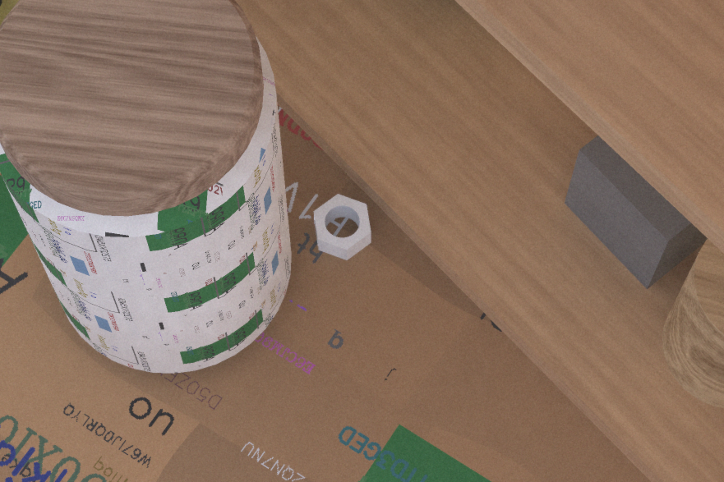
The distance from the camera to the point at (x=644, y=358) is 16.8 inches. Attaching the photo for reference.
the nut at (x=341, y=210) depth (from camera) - 17.5 inches
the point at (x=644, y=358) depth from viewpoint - 16.8 inches
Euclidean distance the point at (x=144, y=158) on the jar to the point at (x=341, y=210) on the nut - 4.6 inches
